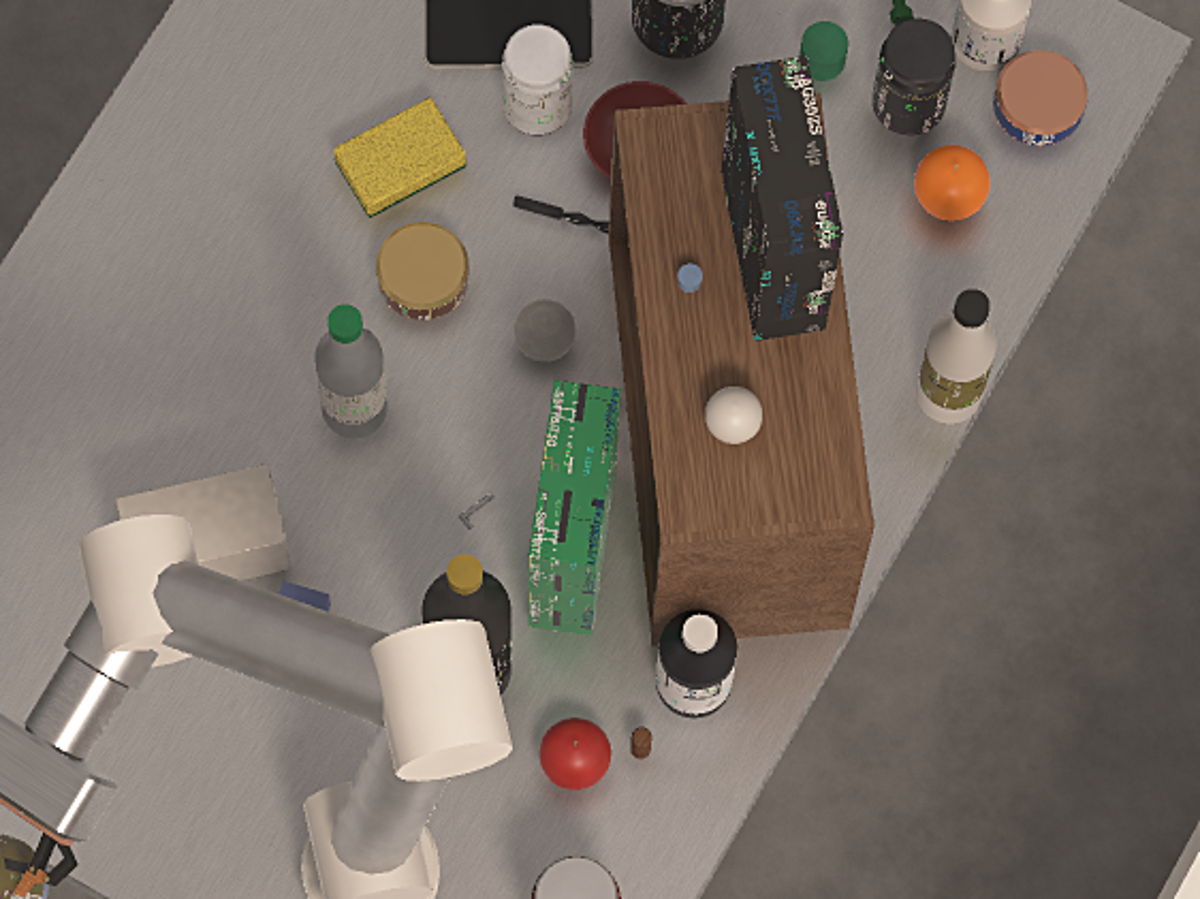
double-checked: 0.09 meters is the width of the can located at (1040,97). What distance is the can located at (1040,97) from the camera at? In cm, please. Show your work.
Physical size ~ 9.0 cm (as stated)
Edge pixels: (996, 86), (1083, 108)
Size in the image = sqrt((1083 - 996)**2 + (108 - 86)**2) = 90 px
Focal length ~ 4520 px
Depth = focal length * physical size / size in the image = 4520 * 9.0 / 90 = 452.0 cm
